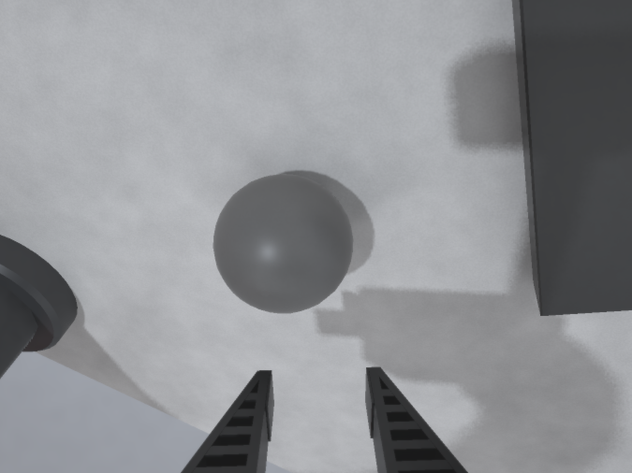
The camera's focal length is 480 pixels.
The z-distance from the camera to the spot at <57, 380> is 182.2 centimeters.
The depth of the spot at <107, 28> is 18.3 centimeters.
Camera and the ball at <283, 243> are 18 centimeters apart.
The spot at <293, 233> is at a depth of 18.1 centimeters.
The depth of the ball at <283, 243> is 18 centimeters.
